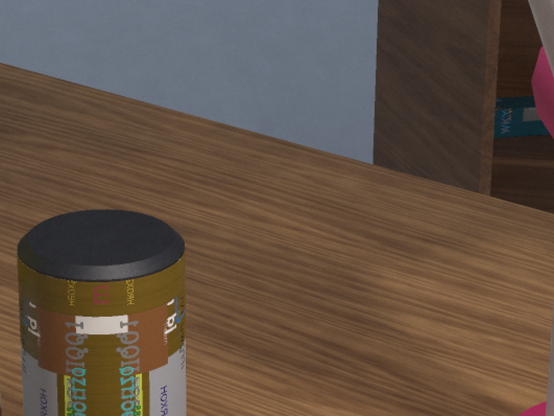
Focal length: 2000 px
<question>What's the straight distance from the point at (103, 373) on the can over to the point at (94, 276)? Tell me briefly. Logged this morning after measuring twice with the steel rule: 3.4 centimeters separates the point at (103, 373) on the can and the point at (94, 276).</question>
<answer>3.4 centimeters, as you mentioned.</answer>
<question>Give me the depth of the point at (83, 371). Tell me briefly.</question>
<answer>Depth: 64.6 centimeters.</answer>
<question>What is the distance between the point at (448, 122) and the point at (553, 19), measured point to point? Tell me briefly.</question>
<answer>It comes to 128.9 centimeters.</answer>
